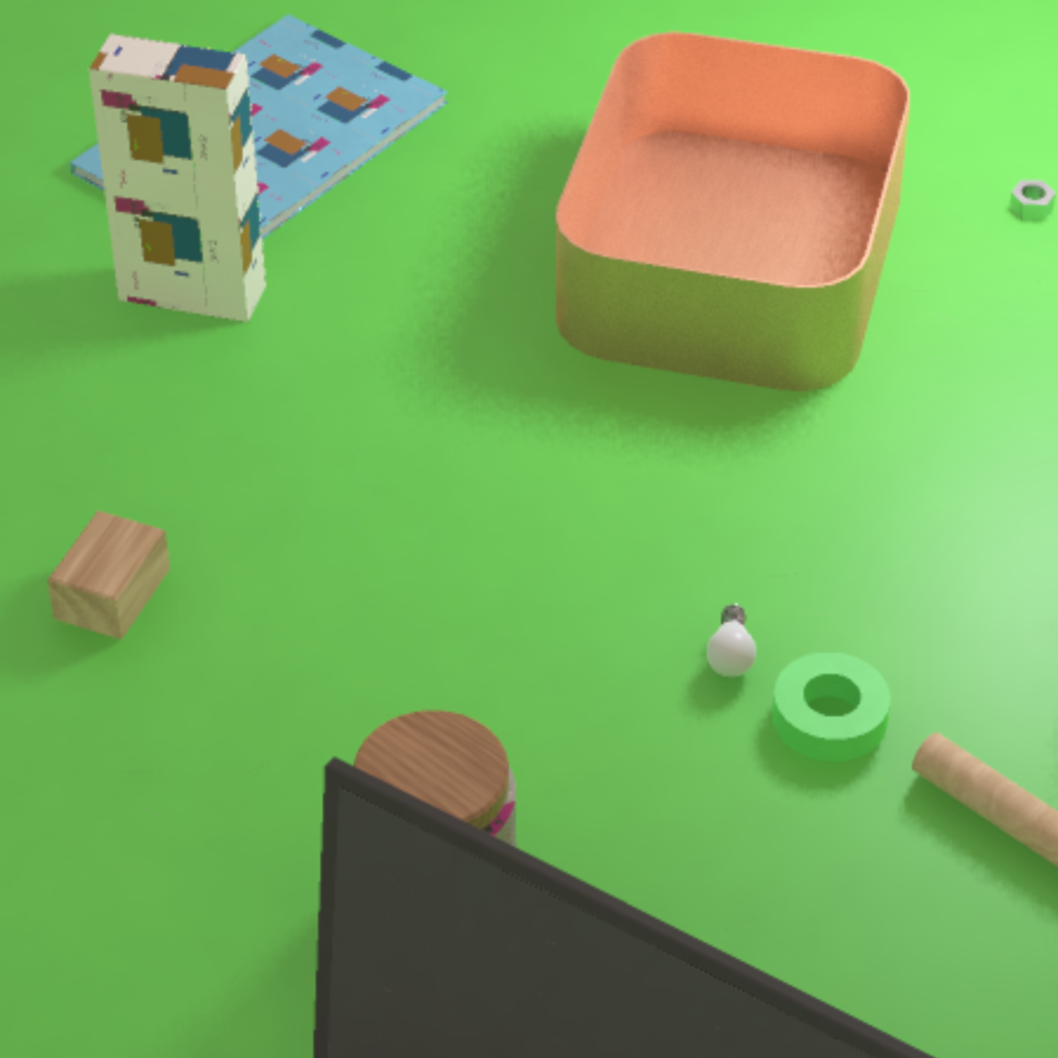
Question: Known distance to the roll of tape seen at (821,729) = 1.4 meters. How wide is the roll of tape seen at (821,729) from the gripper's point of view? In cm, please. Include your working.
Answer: Depth ≈ 140.0 cm, as given
Endpoints: (774, 706), (889, 706)
Span in pixels = 889 - 774 = 115 px
Focal length ≈ 2930 px
Real span = depth × span in pixels / focal length = 140.0 × 115 / 2930 = 5.5 cm
